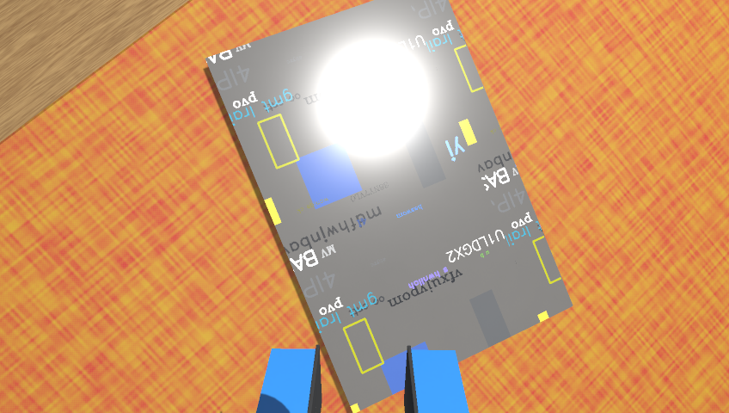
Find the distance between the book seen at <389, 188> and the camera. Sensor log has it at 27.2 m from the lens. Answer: About 27.2 cm, going by the photo. Is 27.2 m a typo?
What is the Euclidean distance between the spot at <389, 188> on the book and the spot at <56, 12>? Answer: It's about 105.2 cm.
